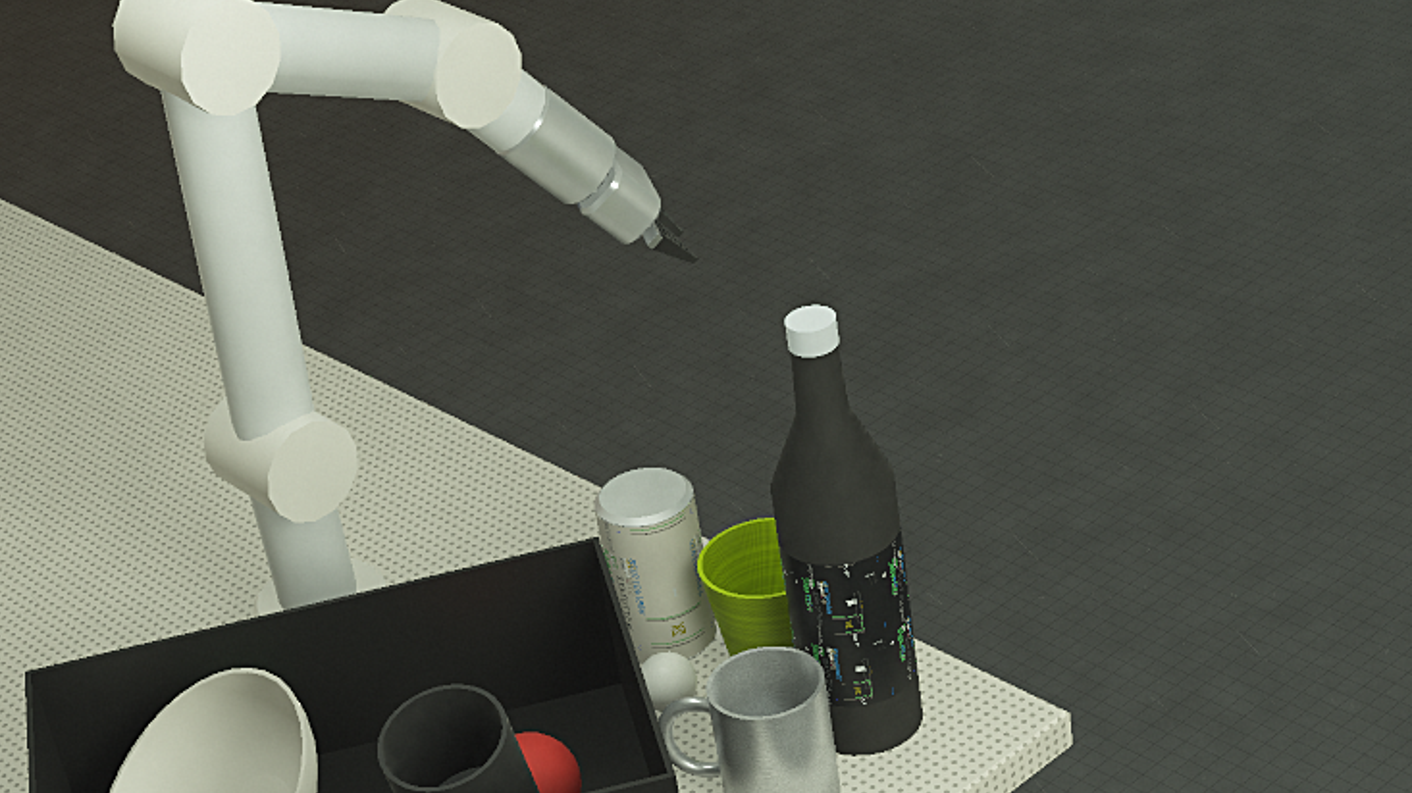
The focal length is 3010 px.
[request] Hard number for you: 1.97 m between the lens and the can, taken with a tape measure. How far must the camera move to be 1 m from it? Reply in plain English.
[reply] That comes to 0.97 m.
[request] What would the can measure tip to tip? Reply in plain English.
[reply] 0.12 m end to end.
